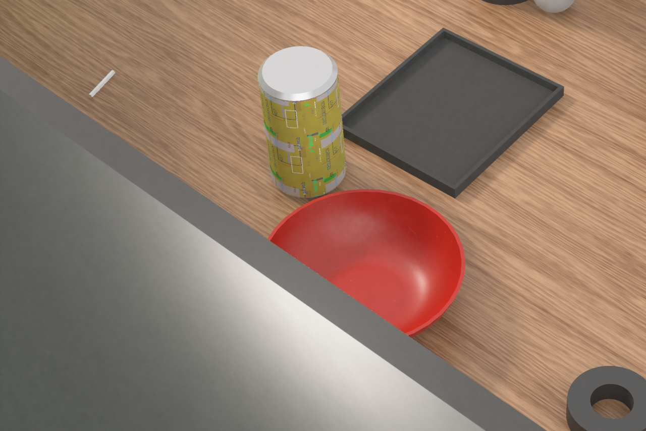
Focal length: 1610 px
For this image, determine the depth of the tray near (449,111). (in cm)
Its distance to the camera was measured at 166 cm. 166 cm.
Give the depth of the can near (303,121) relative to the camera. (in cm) Approximately 151 cm.
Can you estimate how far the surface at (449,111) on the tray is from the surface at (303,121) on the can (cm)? Approximately 21 cm.
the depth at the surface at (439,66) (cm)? Approximately 171 cm.
